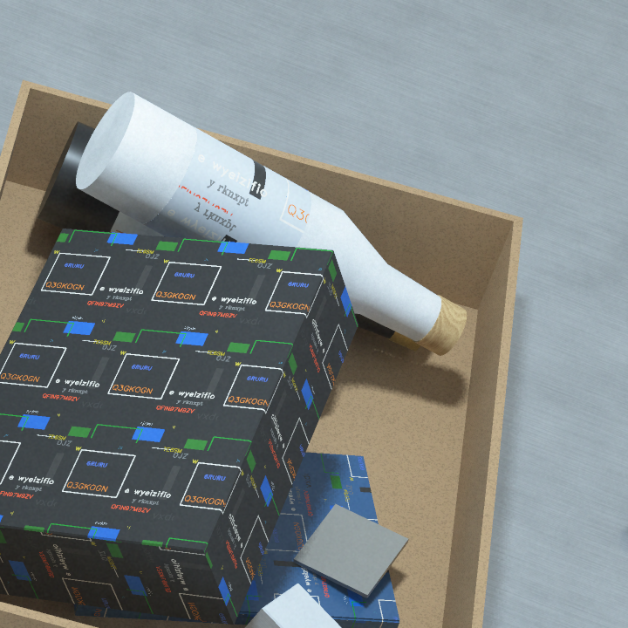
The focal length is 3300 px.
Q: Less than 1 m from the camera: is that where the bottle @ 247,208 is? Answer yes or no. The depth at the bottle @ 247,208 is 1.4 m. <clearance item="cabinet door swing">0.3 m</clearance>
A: no
